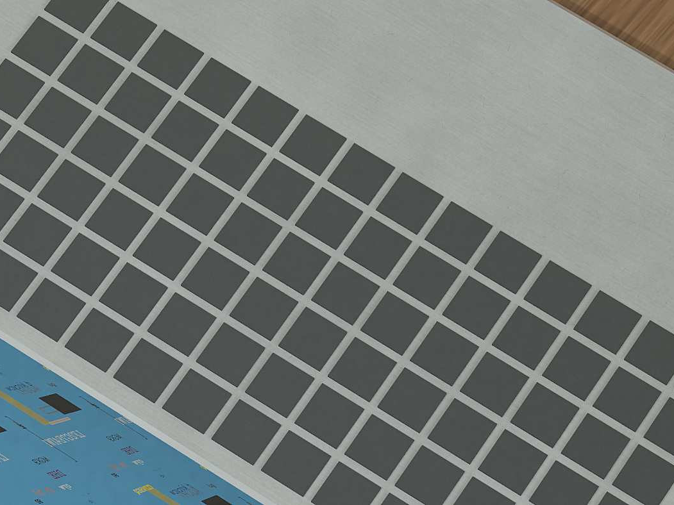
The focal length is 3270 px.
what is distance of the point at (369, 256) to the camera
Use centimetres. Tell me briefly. The depth is 106.1 centimetres.
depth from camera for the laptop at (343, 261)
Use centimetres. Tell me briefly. I'd estimate 106.2 centimetres.
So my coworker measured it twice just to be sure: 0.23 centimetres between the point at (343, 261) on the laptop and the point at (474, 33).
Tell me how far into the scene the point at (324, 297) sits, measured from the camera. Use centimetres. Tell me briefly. 105.6 centimetres.
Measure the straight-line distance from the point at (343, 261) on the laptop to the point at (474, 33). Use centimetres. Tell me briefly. That 0.23 centimetres doesn't fit this picture. I'd estimate 9.3 centimetres.
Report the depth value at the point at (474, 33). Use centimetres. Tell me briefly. 109.3 centimetres or so.
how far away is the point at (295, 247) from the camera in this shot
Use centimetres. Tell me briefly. Depth: 106.3 centimetres.
